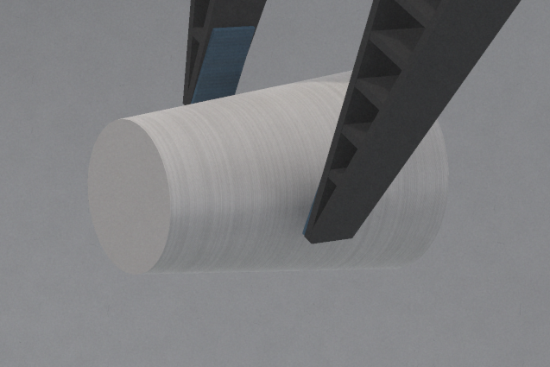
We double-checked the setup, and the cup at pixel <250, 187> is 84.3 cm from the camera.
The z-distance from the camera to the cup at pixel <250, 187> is 84.3 cm.
